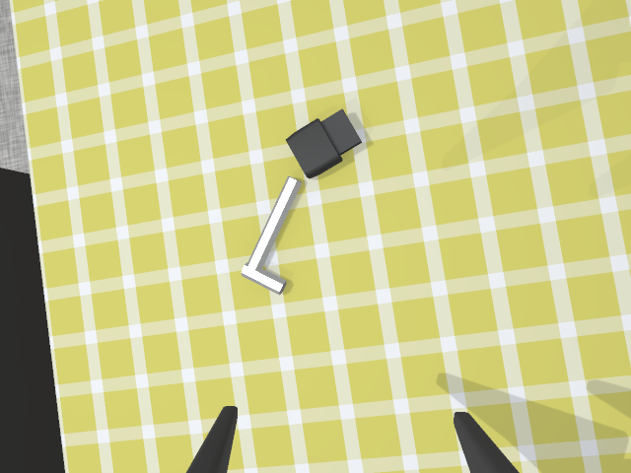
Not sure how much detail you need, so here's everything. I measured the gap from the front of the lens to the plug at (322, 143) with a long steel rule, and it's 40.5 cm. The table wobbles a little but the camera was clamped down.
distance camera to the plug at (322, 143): 40.5 cm
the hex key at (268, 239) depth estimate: 41.7 cm
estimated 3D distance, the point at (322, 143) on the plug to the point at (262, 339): 15.5 cm
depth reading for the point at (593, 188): 38.7 cm
